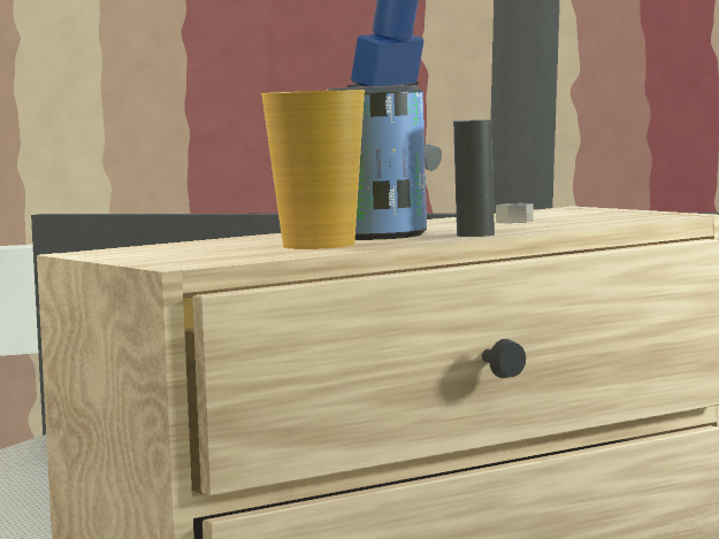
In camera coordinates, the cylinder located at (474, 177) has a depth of 1.4 meters.
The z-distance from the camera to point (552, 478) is 1.4 meters.
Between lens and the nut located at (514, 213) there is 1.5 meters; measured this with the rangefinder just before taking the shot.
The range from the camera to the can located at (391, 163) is 1.4 meters.
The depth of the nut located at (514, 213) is 1.5 meters.
